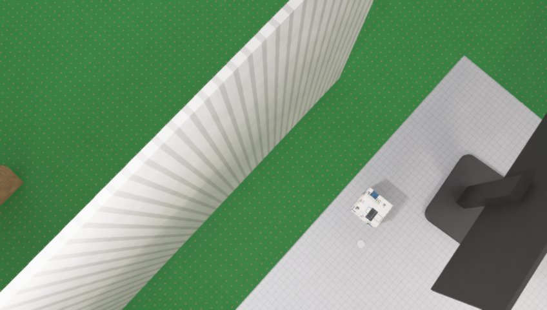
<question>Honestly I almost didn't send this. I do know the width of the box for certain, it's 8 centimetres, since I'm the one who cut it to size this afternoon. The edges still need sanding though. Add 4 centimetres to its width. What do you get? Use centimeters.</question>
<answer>It works out to 12 centimetres.</answer>
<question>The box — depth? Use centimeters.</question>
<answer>119.6 centimetres from the camera.</answer>
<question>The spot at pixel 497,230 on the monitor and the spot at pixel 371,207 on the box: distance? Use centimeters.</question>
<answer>Straight line: 31.5 centimetres.</answer>
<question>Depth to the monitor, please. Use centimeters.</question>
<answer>The depth is 98.2 centimetres.</answer>
